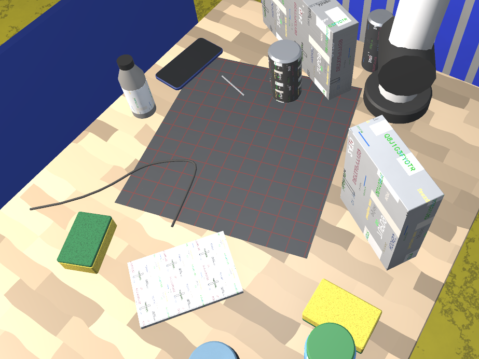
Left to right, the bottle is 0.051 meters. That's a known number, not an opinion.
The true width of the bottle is 0.051 meters.
